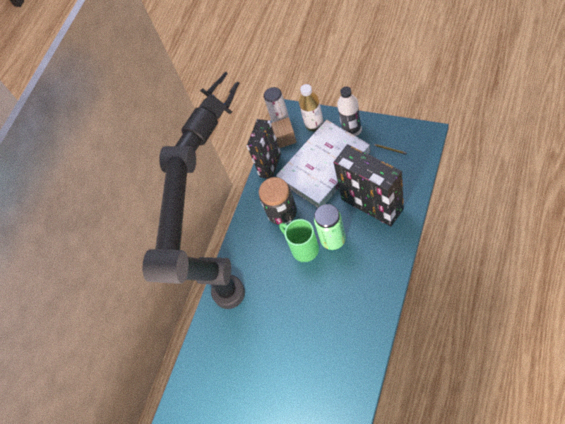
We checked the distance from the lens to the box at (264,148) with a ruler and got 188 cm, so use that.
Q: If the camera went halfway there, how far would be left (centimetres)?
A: 94 cm
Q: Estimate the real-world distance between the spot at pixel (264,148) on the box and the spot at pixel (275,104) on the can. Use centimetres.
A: 17 cm
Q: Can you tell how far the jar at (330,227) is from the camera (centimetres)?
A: 173 cm
